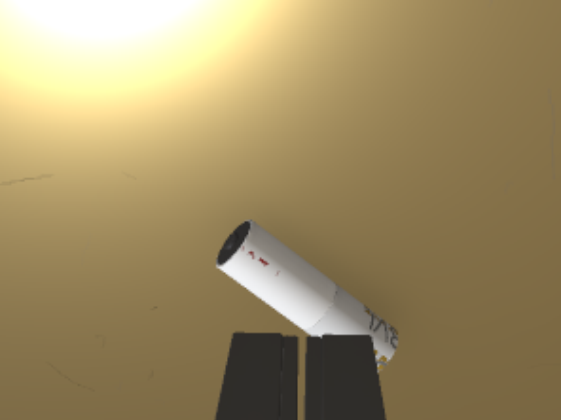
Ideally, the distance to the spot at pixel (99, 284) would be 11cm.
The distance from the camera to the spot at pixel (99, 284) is 23cm.
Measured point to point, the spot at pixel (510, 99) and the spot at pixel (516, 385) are 9.1cm apart.
